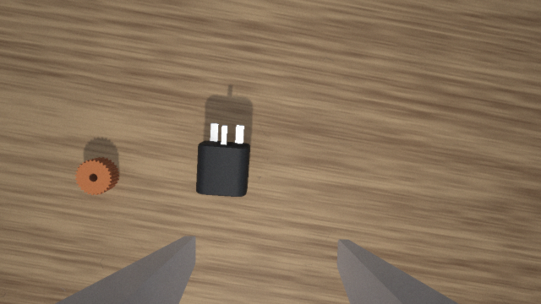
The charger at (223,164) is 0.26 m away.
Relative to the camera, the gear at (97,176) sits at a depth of 0.279 m.
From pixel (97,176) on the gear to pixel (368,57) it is 0.26 m.
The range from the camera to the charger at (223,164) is 0.26 m.
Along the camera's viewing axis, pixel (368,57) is 0.285 m out.
